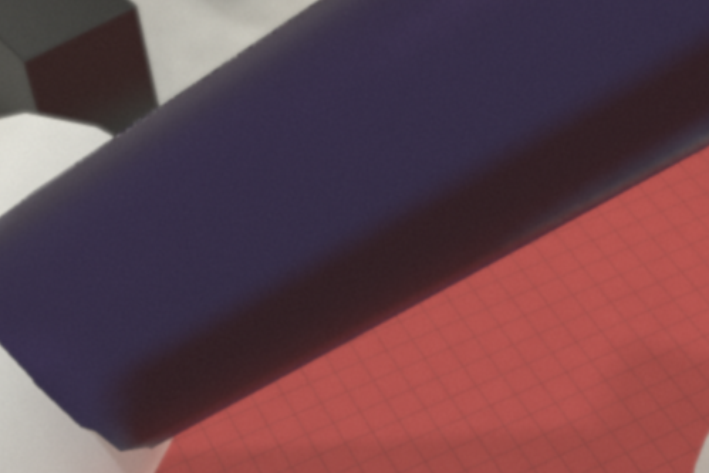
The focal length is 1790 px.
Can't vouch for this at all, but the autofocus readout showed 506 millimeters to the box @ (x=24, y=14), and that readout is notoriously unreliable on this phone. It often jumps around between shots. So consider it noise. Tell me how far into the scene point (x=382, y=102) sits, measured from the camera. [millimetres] 363 millimeters
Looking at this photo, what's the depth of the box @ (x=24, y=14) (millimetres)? 648 millimeters
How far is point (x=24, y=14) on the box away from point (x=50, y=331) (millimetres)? 254 millimeters
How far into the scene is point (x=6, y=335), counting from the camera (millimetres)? 426 millimeters
